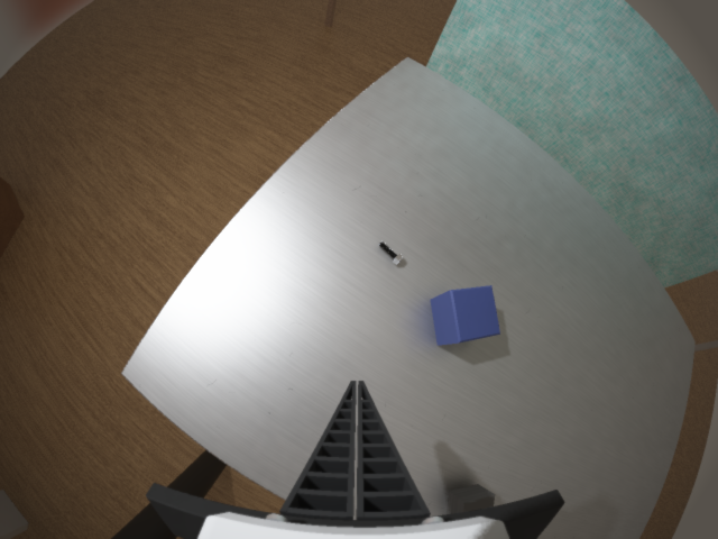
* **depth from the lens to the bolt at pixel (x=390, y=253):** 26 cm.
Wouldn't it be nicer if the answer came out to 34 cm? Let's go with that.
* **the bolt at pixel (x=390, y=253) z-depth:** 26 cm.
